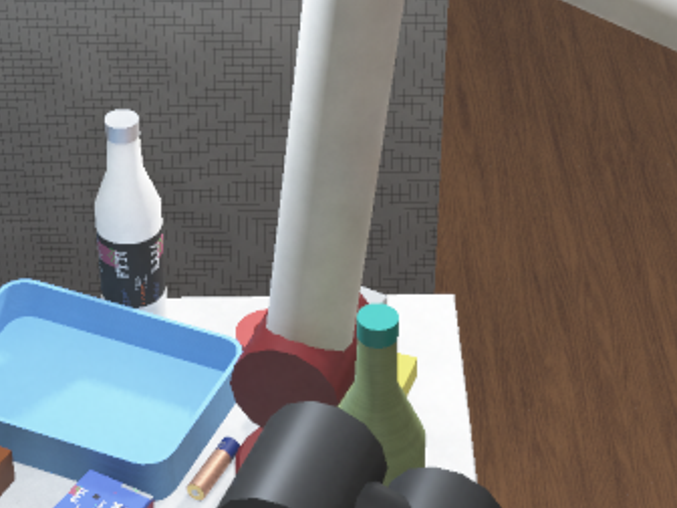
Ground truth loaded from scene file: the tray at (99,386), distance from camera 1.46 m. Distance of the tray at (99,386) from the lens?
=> 1.46 m
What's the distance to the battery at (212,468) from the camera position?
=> 1.37 m
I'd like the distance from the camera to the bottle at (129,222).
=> 1.43 m
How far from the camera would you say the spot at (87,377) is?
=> 1.47 m
